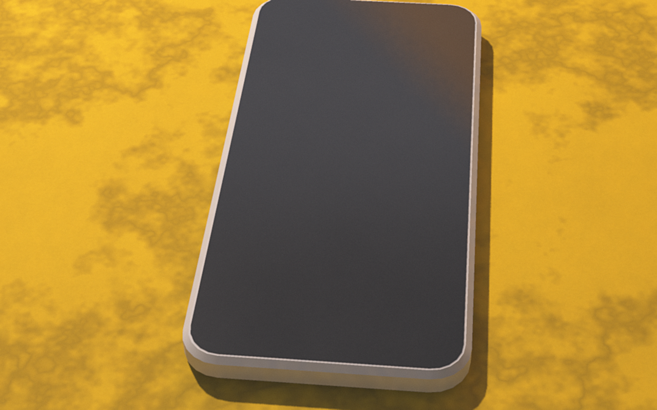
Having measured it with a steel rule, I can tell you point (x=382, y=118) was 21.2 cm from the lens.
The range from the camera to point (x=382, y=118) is 21.2 cm.
